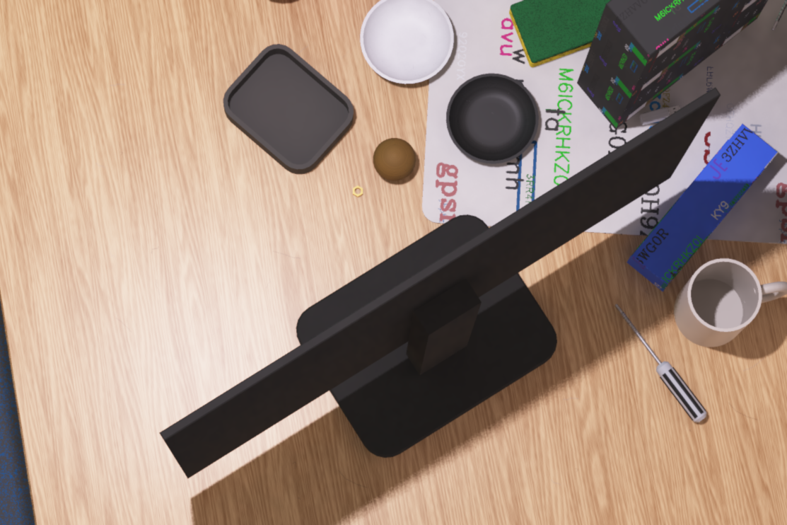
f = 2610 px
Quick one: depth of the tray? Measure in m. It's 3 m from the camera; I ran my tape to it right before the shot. Along the camera's viewing axis, the tray is 3 m out.
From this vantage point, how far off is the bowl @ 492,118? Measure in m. The depth of the bowl @ 492,118 is 2.99 m.
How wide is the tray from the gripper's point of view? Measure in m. Measured across, the tray comes to 0.14 m.
